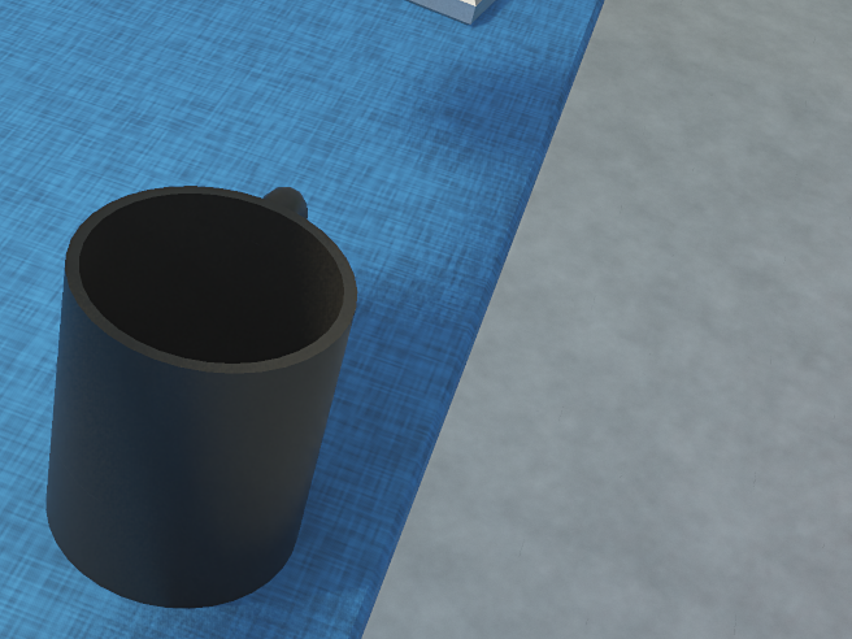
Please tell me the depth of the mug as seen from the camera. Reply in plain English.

32.1 cm, roughly.

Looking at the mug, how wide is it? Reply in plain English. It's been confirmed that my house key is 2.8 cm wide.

6.2 cm

